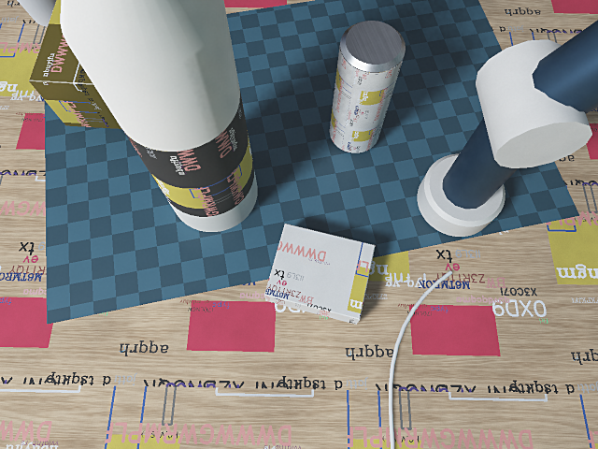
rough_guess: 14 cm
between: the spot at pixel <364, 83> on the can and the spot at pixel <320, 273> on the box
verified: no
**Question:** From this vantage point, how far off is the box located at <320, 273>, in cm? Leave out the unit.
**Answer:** 40

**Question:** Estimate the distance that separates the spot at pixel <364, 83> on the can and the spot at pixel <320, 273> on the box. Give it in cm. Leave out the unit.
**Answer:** 17

